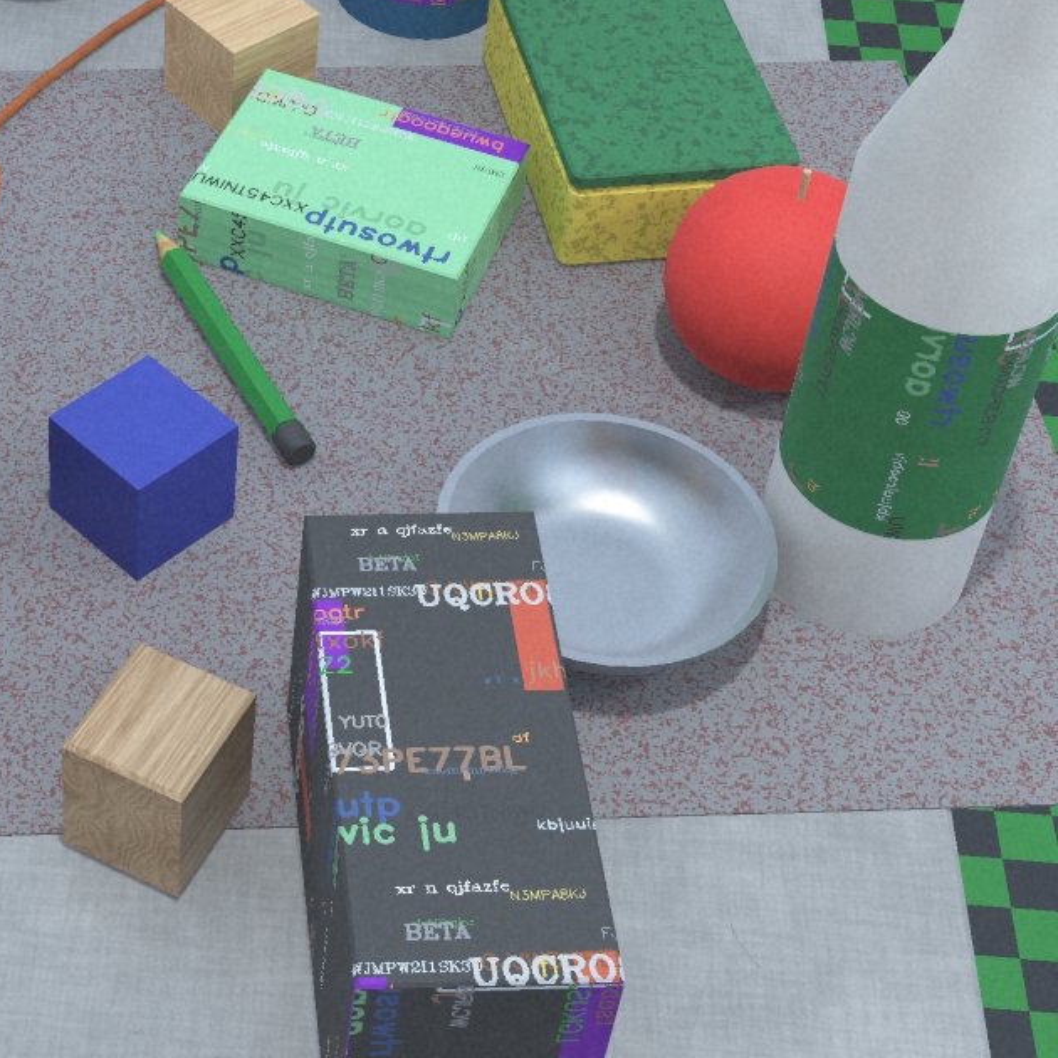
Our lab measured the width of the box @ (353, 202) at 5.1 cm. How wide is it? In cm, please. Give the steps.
True span ≈ 5.1 cm (as stated)
Answer: 5.1 cm
